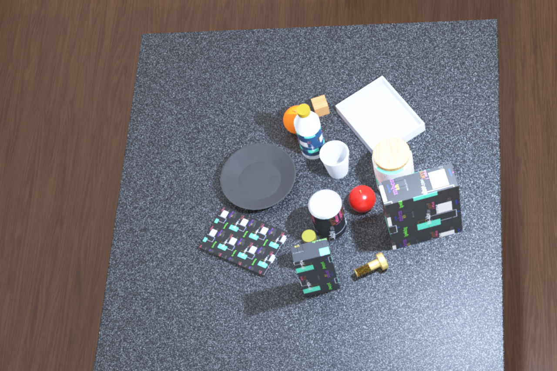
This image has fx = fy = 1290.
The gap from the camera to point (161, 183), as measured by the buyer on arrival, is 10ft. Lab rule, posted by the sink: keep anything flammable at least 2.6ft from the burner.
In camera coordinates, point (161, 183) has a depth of 10ft.
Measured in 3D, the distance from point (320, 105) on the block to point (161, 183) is 1.4ft.
